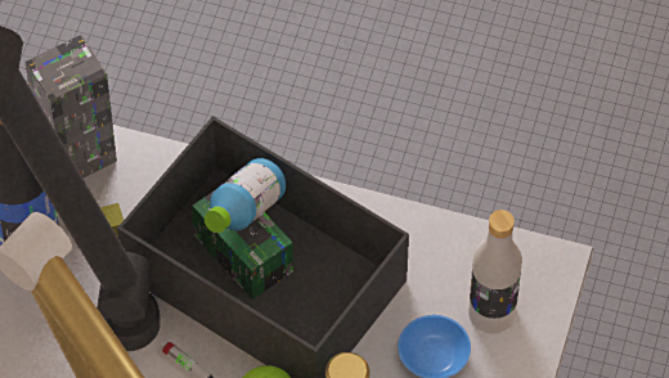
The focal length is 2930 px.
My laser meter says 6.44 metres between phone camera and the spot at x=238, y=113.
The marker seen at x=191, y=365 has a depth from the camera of 4.97 metres.
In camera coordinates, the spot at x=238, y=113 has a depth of 6.44 metres.
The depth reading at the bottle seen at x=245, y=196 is 4.91 metres.
